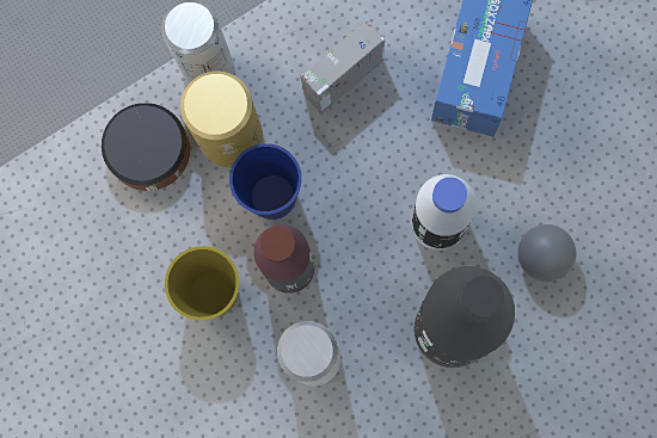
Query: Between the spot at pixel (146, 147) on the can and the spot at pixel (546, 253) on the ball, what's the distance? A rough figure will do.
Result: 41 centimeters
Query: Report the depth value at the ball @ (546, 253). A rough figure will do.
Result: 107 centimeters
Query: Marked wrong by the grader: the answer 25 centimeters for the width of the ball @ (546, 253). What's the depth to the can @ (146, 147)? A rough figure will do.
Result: 111 centimeters
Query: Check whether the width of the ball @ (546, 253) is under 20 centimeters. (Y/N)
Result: Y
